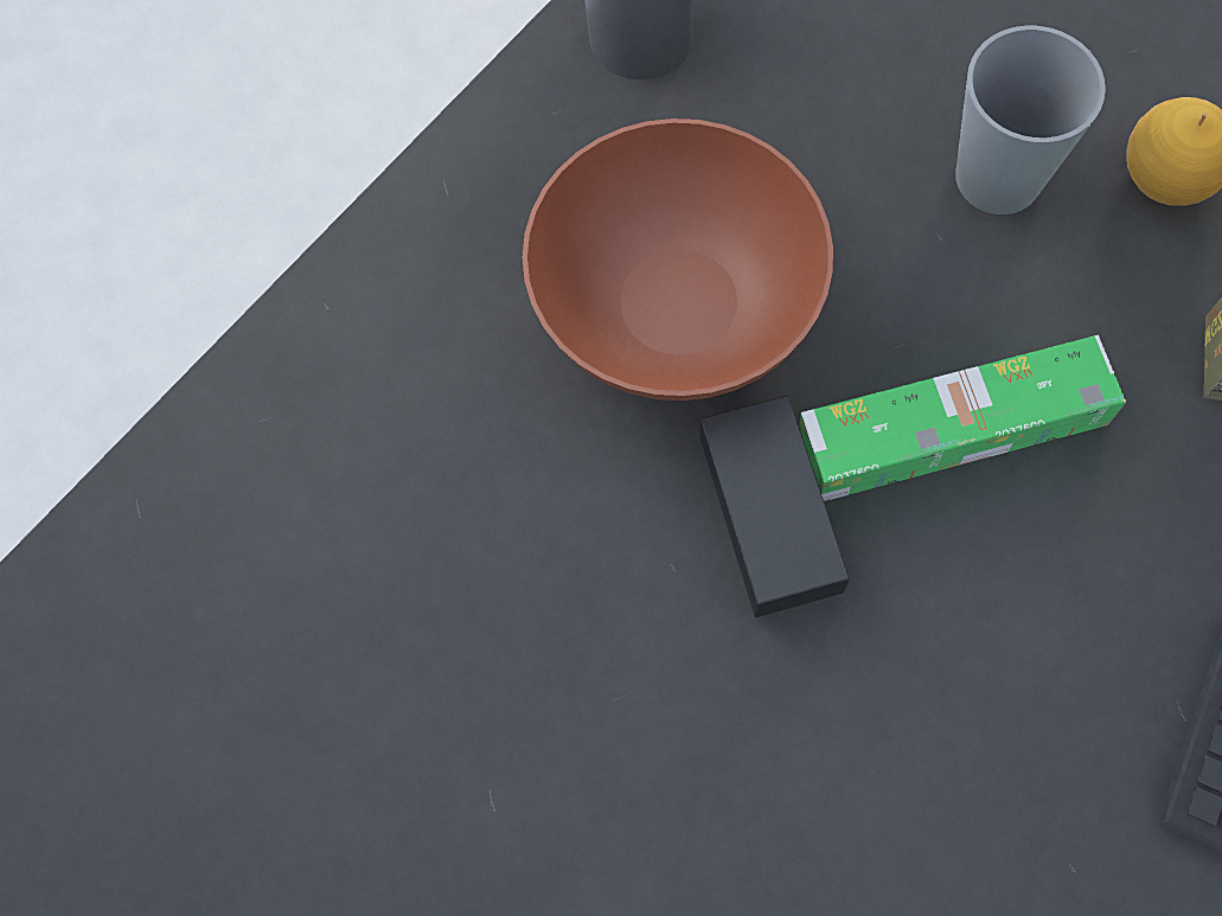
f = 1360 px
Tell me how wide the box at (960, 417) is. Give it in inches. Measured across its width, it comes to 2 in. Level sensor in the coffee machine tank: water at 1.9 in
2 in
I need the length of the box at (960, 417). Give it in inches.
about 7 in
